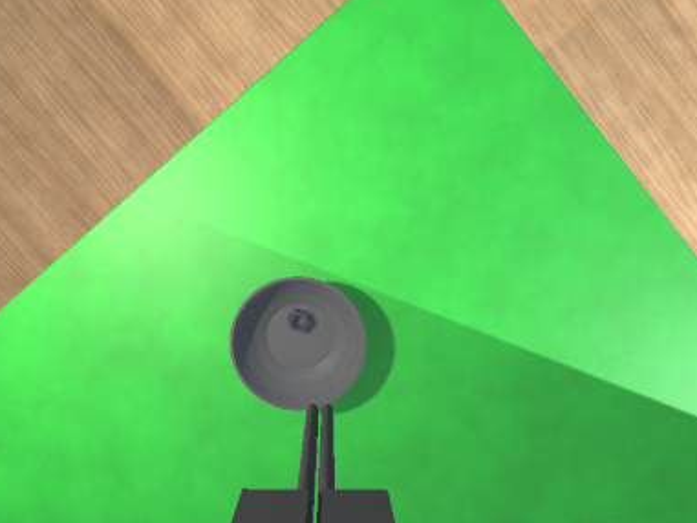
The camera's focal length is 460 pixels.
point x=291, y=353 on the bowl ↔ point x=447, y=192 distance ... 21.6 cm.
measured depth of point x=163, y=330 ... 44.7 cm.
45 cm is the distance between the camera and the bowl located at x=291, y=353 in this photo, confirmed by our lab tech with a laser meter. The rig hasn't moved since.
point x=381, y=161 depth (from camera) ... 44.5 cm.
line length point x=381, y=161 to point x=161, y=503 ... 40.9 cm.
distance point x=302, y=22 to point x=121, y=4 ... 42.3 cm.
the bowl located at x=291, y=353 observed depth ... 45 cm.
